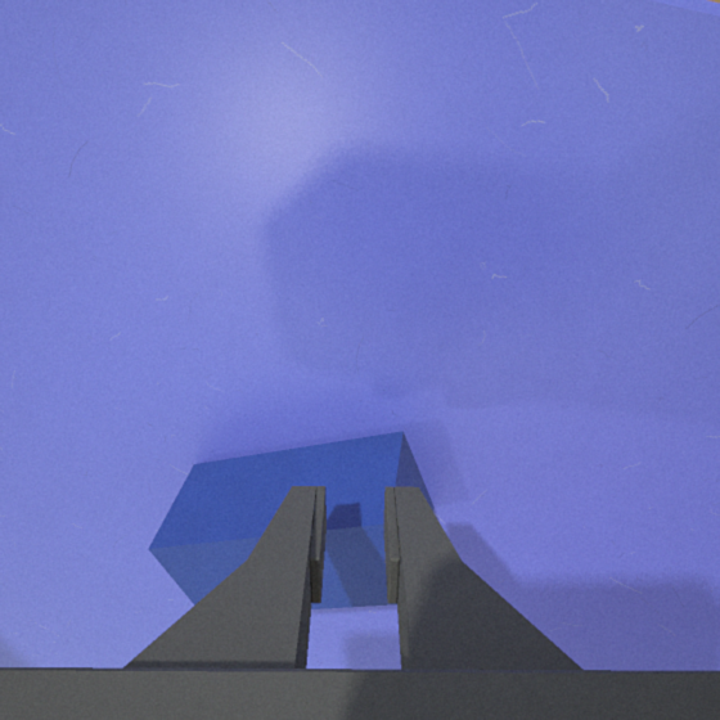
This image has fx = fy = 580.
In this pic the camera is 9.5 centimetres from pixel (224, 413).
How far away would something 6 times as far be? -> 57 centimetres
